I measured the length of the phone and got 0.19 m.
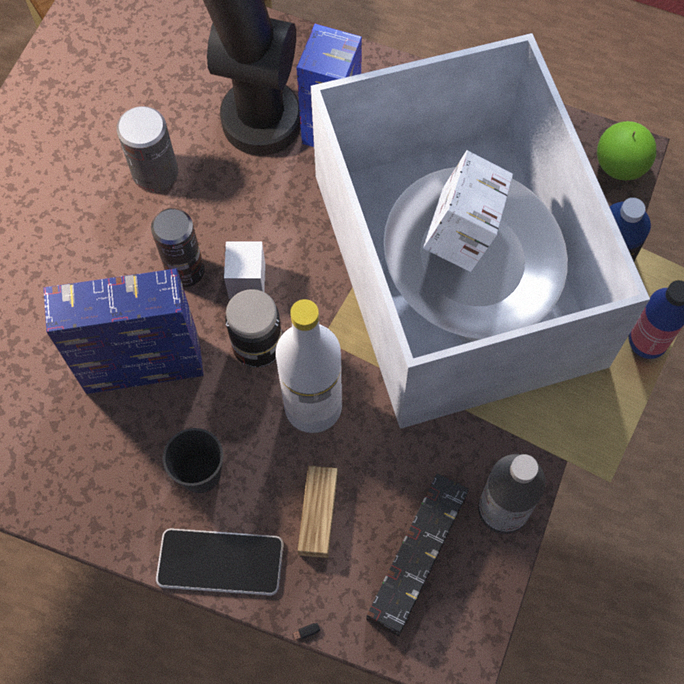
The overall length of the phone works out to 0.19 m.
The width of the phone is 0.09 m.
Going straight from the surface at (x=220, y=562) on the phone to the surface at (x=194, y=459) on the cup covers 0.18 m.
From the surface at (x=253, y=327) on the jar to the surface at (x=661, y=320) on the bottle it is 0.65 m.
